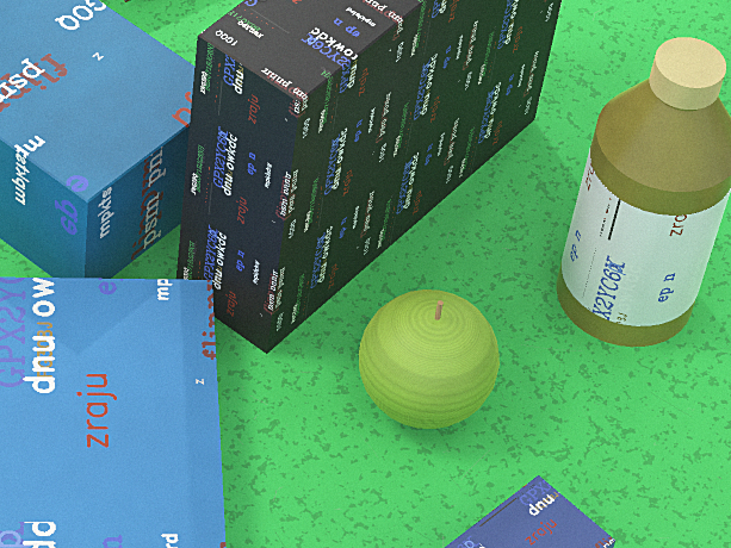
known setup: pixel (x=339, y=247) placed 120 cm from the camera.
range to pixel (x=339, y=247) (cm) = 120
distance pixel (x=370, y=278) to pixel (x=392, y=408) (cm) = 9.8
